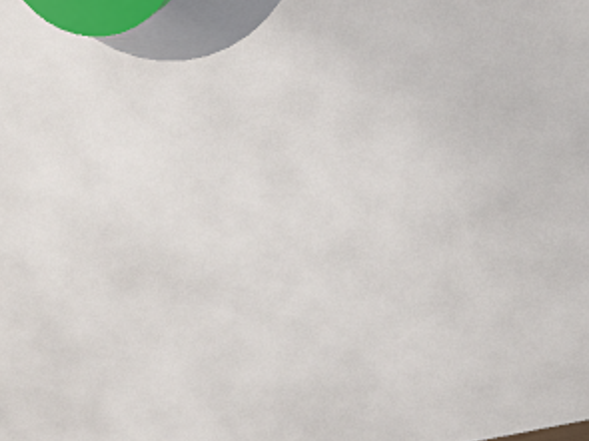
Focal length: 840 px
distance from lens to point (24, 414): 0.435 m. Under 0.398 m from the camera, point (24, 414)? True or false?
false
